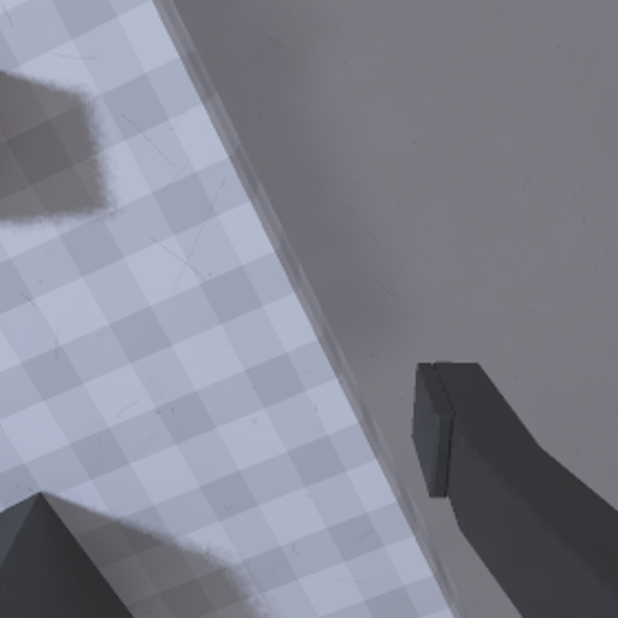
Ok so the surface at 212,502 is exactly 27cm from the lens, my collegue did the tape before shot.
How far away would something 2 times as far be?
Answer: 54cm
